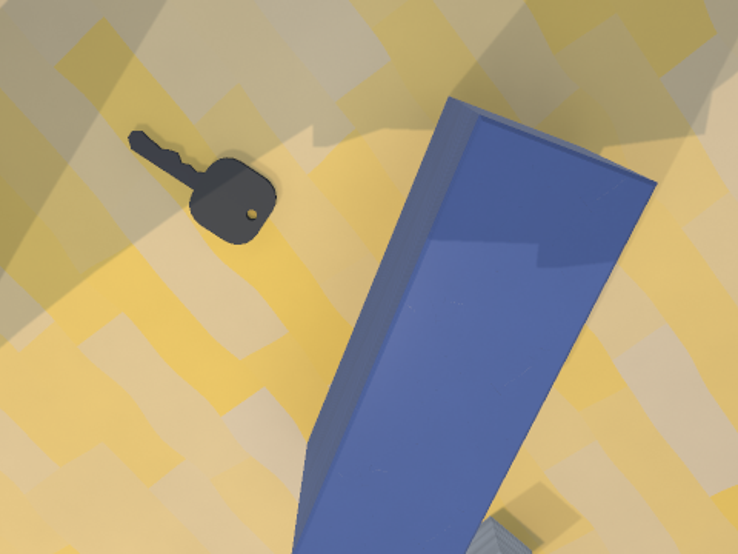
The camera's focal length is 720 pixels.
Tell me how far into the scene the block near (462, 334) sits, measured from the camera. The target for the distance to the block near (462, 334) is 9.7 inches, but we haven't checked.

7.7 inches

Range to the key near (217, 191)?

9.9 inches

